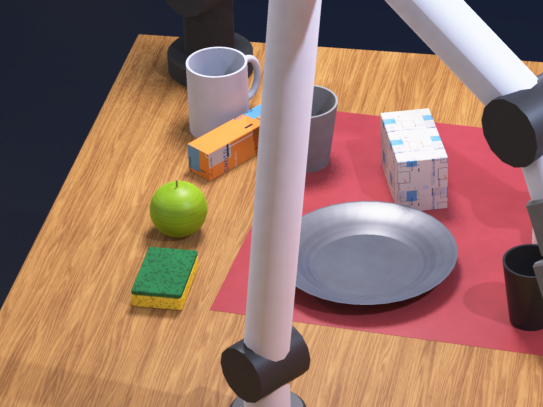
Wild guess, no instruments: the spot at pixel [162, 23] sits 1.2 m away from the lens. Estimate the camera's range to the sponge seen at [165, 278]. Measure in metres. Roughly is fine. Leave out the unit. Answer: 2.7
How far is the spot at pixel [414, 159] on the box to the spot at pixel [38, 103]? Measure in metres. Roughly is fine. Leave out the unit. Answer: 2
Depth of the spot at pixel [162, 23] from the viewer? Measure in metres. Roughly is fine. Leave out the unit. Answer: 5
